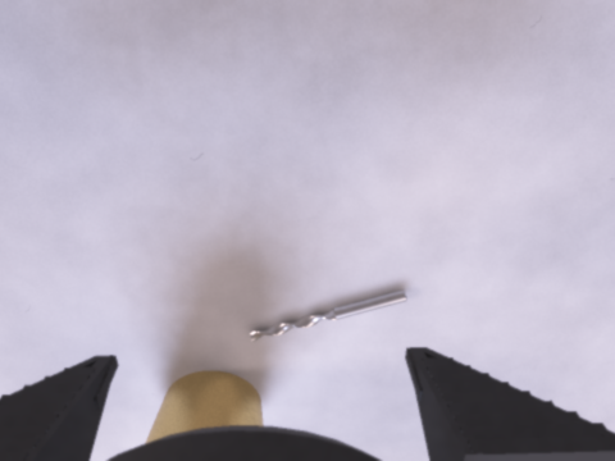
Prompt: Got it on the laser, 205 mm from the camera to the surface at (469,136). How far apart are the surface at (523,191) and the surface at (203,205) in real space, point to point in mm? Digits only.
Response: 153

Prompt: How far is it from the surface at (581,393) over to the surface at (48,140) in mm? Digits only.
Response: 337

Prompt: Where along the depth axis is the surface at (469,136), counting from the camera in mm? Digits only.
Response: 205

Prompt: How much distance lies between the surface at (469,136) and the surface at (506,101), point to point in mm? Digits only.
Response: 20

